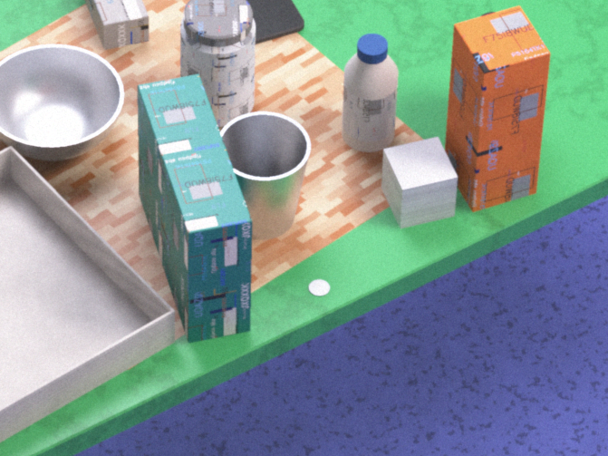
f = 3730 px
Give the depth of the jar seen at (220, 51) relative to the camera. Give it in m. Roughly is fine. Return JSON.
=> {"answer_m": 3.6}
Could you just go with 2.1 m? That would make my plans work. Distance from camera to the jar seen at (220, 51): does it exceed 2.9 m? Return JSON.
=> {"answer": true}
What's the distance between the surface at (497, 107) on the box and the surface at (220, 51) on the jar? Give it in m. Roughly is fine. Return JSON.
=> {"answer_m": 0.3}
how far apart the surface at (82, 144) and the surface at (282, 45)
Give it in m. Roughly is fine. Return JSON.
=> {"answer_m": 0.3}
